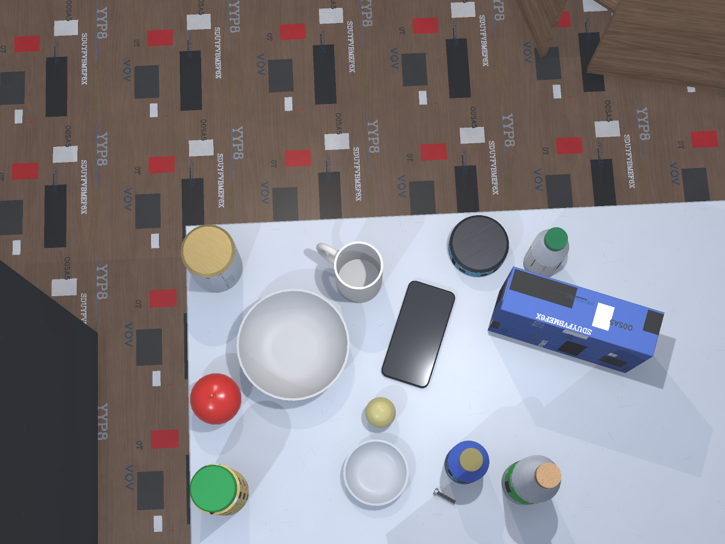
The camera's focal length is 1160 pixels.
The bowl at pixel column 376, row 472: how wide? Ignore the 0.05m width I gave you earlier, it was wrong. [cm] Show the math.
Depth ≈ 160.7 cm
Opposite edges: (346, 487), (405, 458)
Apparent span = √((405 - 346)² + (487 - 458)²) = 66 px
Real span = depth × apparent span / focal length = 160.7 × 66 / 1160 = 9.1 cm
